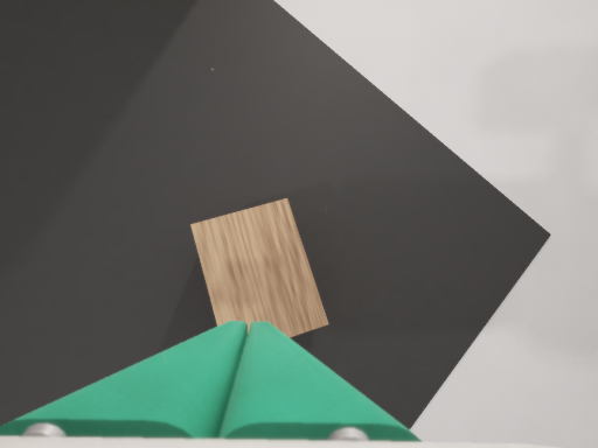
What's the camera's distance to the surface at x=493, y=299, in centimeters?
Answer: 17.6cm.
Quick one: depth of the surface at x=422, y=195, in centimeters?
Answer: 18.6cm.
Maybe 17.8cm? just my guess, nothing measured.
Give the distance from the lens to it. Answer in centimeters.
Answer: 18.6cm.
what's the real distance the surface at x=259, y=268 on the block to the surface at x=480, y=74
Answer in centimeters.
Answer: 16.4cm.
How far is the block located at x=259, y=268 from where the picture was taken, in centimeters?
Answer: 13.7cm.
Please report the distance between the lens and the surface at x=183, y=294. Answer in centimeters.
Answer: 16.3cm.
